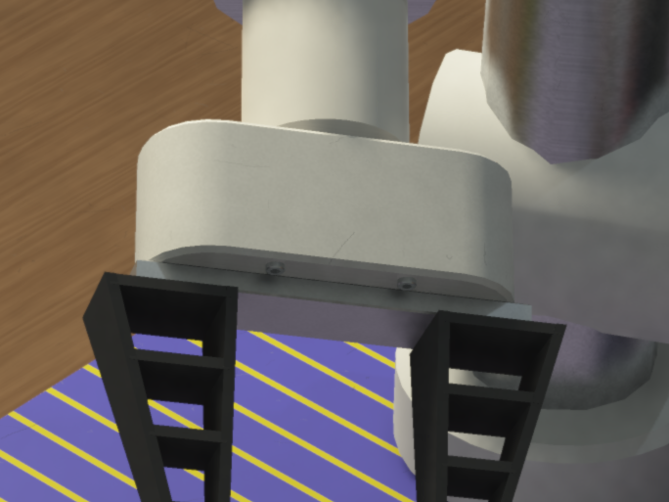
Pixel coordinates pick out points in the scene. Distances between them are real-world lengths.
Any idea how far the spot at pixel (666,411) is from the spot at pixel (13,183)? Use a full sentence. Taking depth into account, the spot at pixel (666,411) and the spot at pixel (13,183) are 1486 mm apart.
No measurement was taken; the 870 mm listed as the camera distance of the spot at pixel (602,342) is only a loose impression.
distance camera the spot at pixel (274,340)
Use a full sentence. The spot at pixel (274,340) has a depth from the camera of 1332 mm.
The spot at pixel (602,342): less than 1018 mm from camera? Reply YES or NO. NO.
